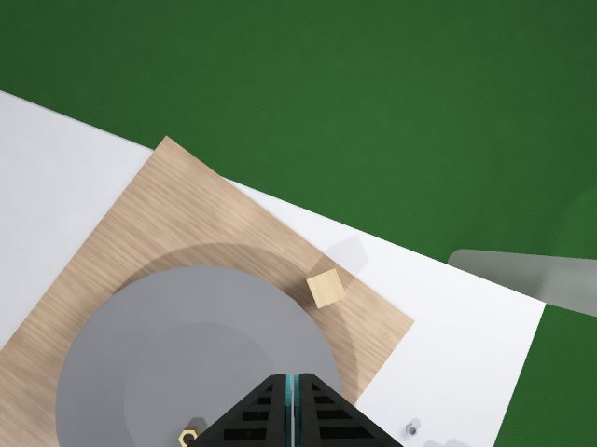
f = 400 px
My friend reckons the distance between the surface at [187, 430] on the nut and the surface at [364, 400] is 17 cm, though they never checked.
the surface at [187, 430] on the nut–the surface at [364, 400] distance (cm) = 16.5
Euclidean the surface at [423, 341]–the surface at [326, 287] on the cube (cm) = 11.3
